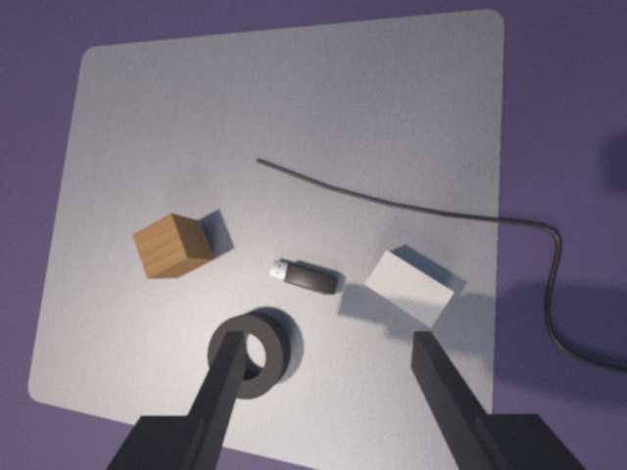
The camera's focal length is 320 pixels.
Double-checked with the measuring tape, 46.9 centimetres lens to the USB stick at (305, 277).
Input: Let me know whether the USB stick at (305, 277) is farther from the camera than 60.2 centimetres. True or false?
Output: false
